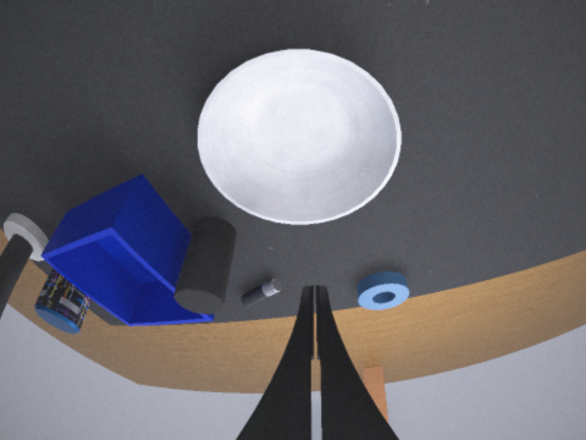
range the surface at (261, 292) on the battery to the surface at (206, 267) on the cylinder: 5.3 inches
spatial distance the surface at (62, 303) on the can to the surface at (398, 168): 16.4 inches
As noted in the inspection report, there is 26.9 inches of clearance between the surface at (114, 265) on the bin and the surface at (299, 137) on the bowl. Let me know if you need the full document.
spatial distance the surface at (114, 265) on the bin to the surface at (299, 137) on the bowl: 26.9 inches
